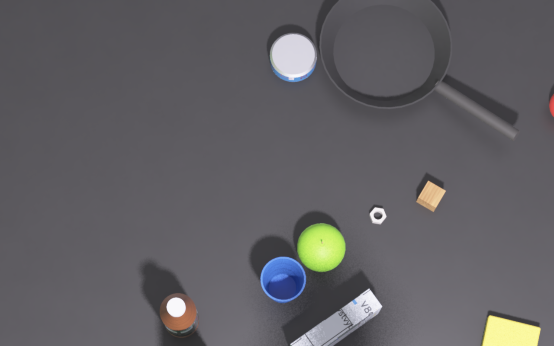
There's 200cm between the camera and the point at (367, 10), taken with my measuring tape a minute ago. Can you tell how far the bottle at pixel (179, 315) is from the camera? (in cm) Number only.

177

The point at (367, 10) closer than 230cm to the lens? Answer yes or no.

yes

